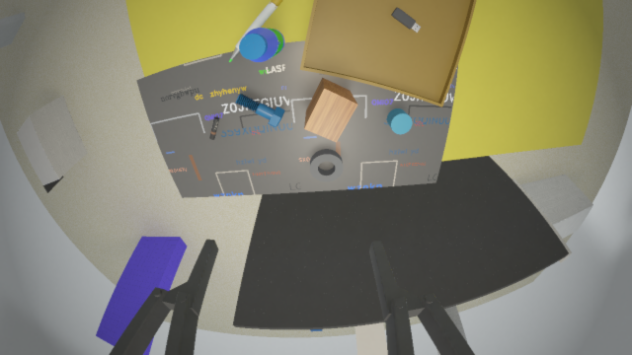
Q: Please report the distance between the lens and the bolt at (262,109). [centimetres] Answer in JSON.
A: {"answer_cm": 34.8}
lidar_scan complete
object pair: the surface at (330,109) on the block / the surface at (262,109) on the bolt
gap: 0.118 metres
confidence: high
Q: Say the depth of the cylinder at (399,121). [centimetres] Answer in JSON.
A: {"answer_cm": 36}
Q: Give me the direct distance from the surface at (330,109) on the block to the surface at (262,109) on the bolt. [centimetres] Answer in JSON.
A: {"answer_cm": 11.8}
